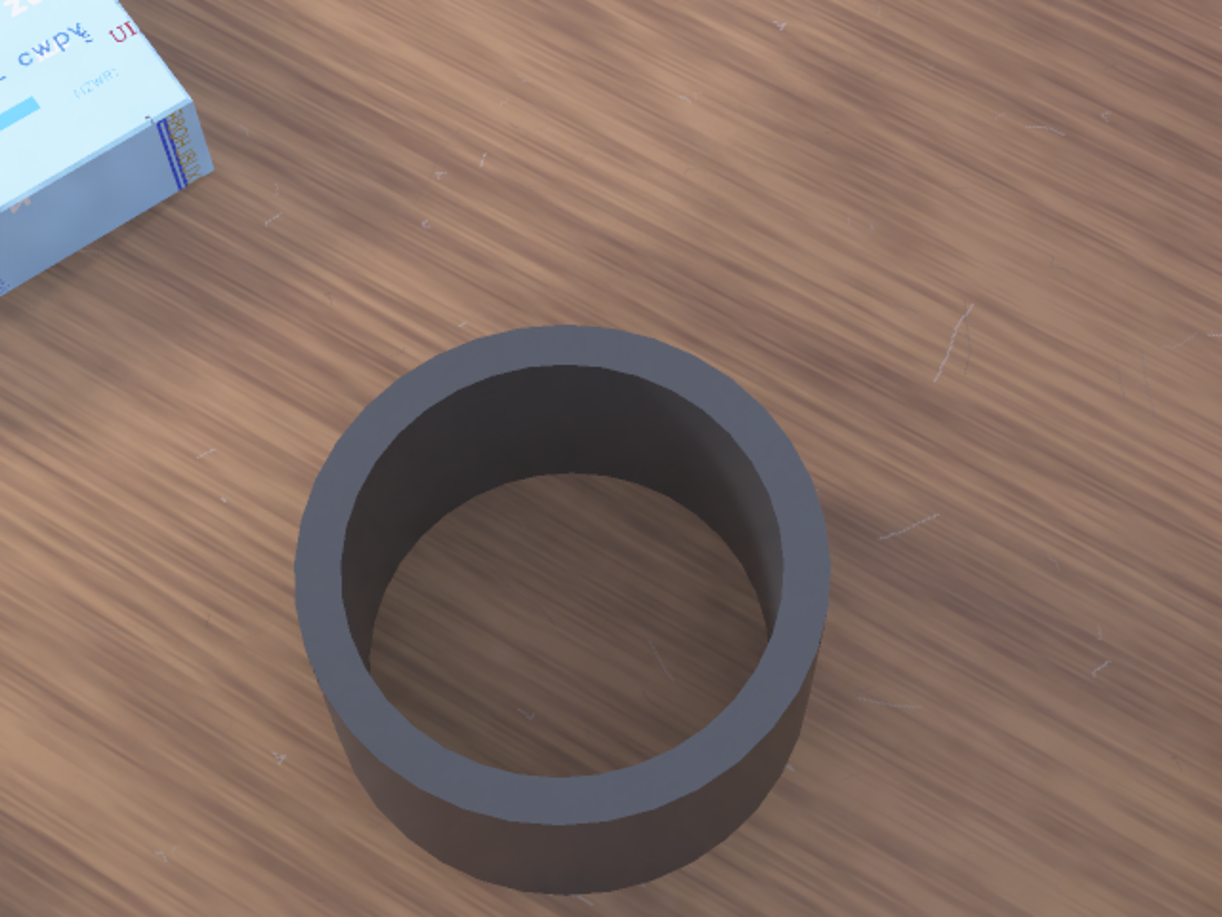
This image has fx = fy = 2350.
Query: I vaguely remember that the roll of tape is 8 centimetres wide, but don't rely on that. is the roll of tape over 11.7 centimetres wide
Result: no
